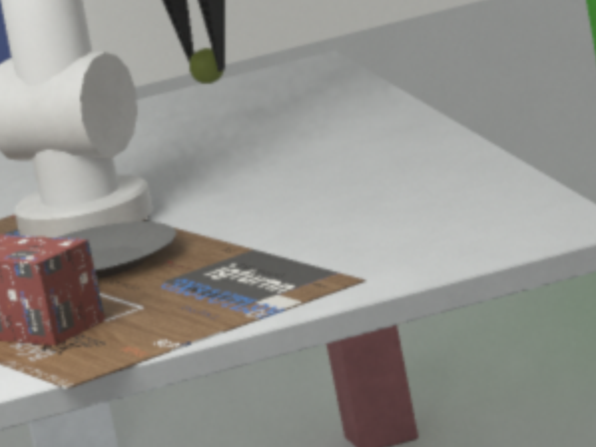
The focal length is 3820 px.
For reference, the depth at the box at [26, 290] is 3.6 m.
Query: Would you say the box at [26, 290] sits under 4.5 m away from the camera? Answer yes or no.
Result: yes
